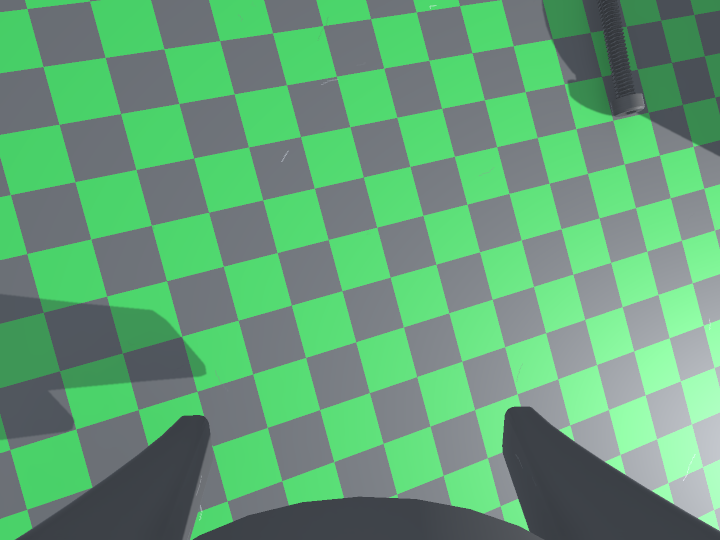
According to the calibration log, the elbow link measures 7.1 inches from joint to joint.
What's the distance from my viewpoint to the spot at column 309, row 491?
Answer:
6.3 inches
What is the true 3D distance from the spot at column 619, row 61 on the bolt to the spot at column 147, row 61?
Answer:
5.5 inches
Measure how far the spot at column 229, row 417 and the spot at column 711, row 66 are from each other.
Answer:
7.6 inches
